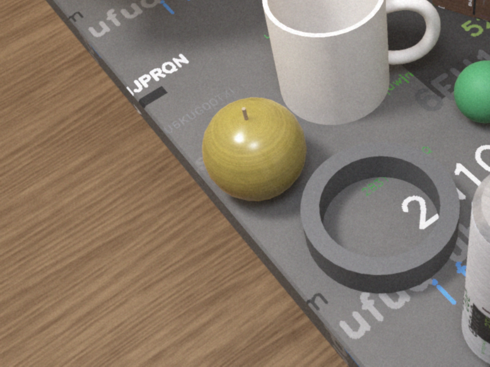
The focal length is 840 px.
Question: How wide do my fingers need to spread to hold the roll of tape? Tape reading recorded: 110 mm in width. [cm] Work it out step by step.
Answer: Actual span = 11.0 cm, as given
So the width is 11.0 cm.
